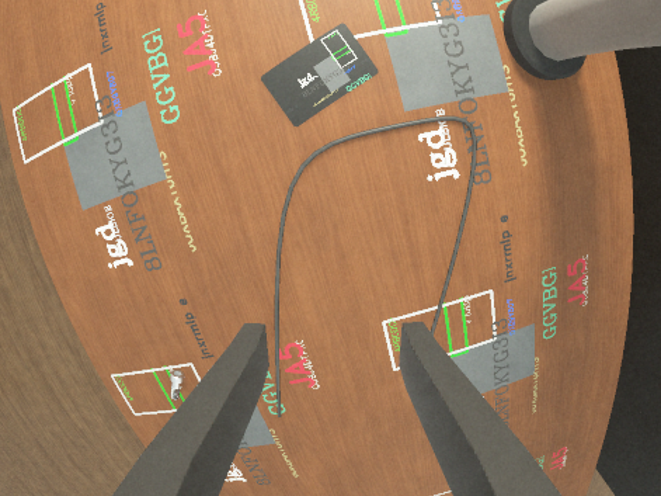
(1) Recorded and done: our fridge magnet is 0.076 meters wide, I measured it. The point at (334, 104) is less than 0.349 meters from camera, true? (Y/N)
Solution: Y
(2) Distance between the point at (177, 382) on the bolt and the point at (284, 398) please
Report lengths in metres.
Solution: 0.116
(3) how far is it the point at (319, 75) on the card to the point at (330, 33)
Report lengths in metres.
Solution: 0.039
